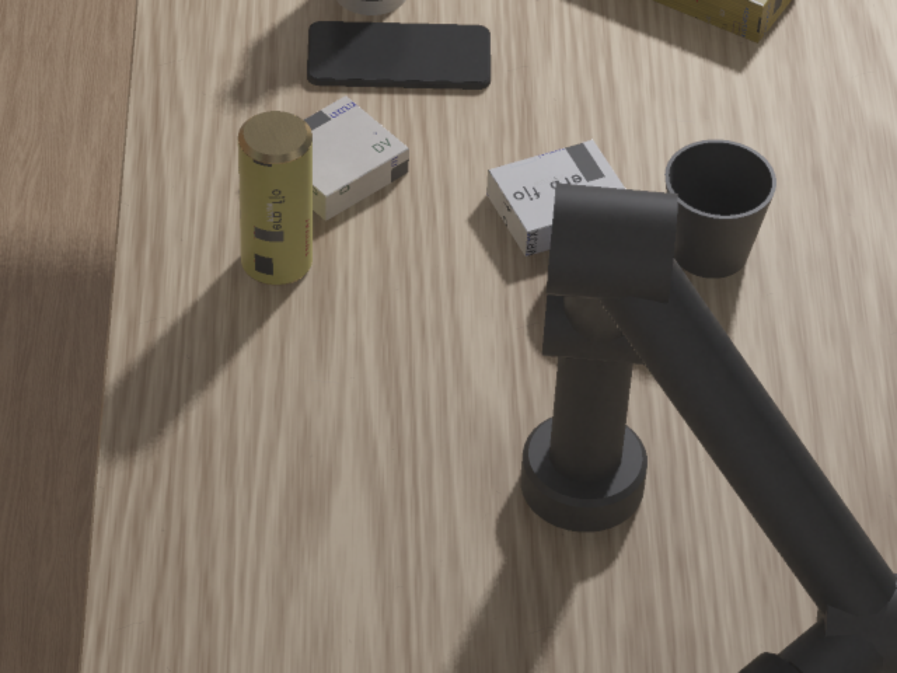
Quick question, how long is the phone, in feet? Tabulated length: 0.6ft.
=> 0.6ft.
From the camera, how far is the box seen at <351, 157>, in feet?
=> 9.4ft.
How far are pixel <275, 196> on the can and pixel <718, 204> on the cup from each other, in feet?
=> 1.4ft.
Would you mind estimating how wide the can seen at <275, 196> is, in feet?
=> 0.2ft.
